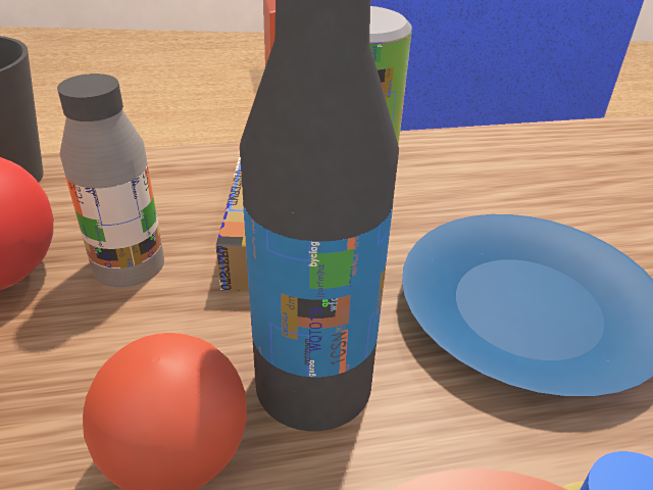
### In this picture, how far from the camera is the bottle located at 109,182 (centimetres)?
32 centimetres.

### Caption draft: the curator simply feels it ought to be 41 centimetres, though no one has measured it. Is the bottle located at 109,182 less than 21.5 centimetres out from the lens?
No.

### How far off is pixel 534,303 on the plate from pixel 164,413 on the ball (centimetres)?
22.9 centimetres.

